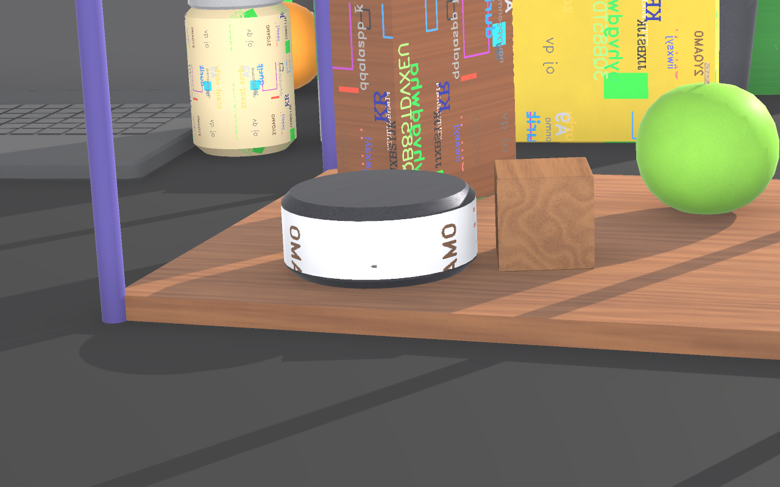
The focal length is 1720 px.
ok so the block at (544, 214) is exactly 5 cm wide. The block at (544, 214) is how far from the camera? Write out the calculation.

Real span = 5.0 cm, as given
Edges: (495, 215), (593, 212)
Span in the image = √((593 - 495)² + (215 - 212)²) = 98 px
Depth = focal length · real span / span in the image = 1720 · 5.0 / 98 = 87.8 cm
